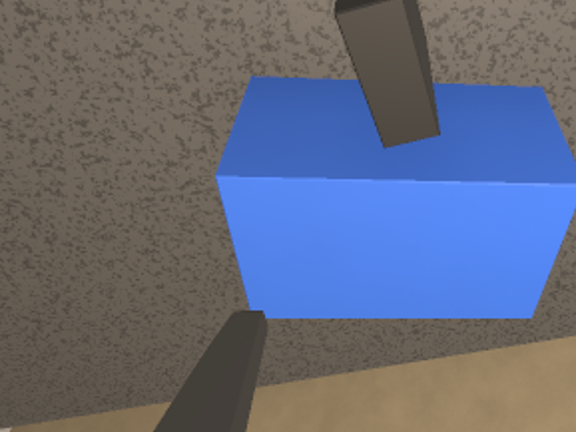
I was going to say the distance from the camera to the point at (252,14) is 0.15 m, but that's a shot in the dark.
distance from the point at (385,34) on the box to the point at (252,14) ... 0.123 m
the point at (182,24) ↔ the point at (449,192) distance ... 0.173 m
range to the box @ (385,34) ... 0.182 m
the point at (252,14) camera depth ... 0.286 m
